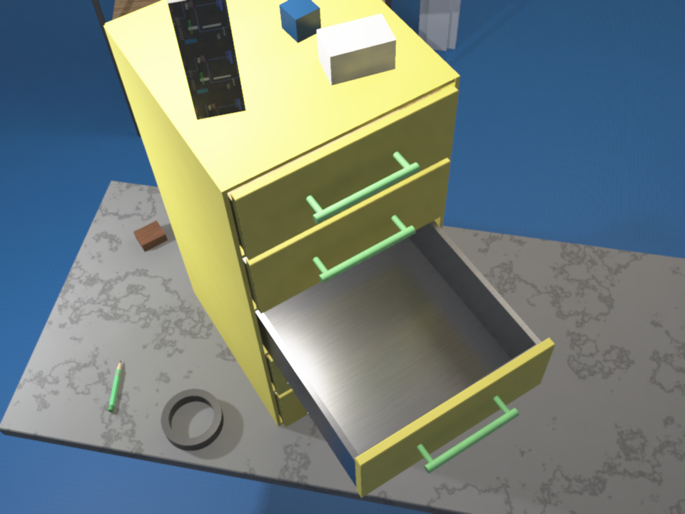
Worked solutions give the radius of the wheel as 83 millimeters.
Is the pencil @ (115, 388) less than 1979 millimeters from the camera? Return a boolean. true
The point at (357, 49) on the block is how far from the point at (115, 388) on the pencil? 793 millimeters
